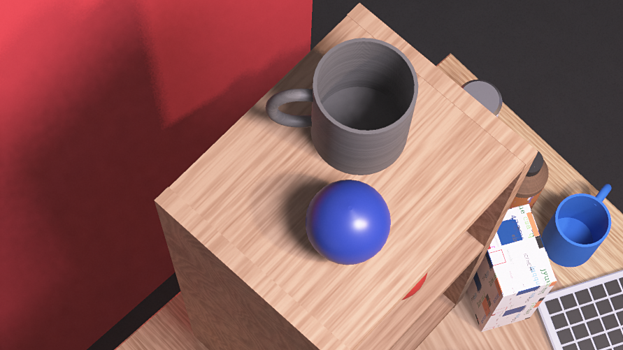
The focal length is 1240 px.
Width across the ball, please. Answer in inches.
Around 2.6 in.
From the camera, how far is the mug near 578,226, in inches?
Around 59.2 in.
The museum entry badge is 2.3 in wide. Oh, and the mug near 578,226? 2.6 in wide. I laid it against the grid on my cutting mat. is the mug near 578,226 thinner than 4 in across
Yes.
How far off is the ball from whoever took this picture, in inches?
Around 36.7 in.
